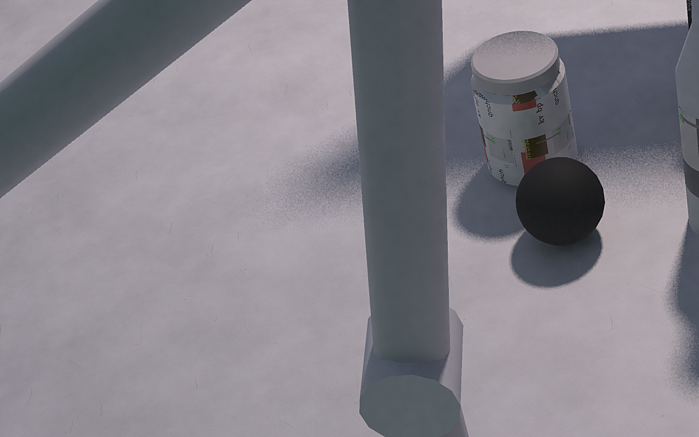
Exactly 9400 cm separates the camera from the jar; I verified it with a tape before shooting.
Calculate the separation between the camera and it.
That 9400 cm doesn't fit this picture. I'd estimate 109.8 cm.
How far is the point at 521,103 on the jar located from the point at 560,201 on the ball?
I'd say 8.9 cm.
